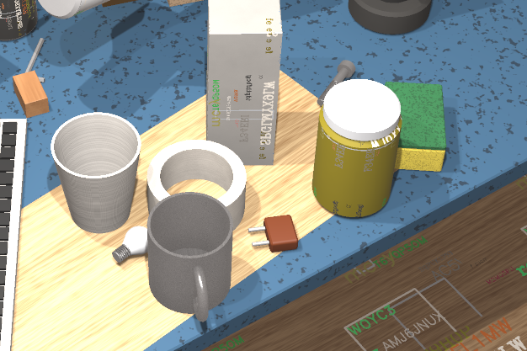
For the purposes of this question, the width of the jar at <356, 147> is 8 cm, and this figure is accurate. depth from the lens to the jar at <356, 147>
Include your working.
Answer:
Actual span ≈ 8.0 cm (from the question)
Opposite edges: (316, 141), (396, 154)
Apparent span = sqrt((396 - 316)^2 + (154 - 141)^2) = 81 px
Focal length ≈ 1340 px
Depth = focal length * actual span / apparent span = 1340 * 8.0 / 81 = 132.3 cm
